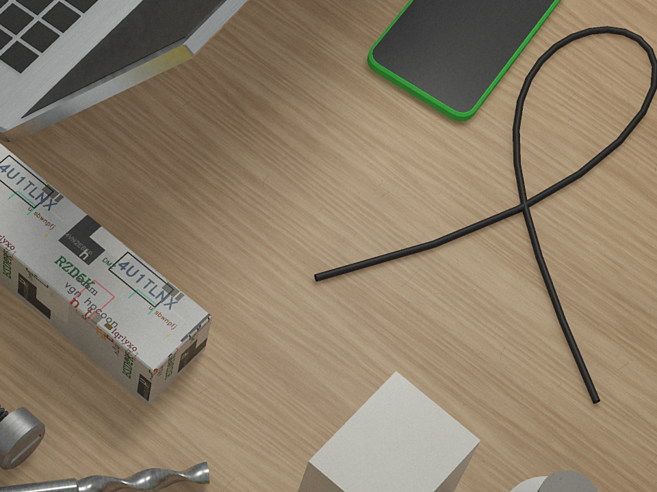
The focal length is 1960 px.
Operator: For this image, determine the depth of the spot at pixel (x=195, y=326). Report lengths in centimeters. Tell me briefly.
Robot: Somewhere near 101.7 centimetres.
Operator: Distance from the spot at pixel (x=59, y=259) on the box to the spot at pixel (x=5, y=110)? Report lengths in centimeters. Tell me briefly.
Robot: The distance is about 11.9 centimetres.
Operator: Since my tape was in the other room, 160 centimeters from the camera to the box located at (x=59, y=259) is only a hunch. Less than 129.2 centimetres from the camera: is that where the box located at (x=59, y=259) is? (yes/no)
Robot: yes
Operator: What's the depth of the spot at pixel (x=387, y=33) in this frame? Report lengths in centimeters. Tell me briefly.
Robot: Close to 117.5 centimetres.
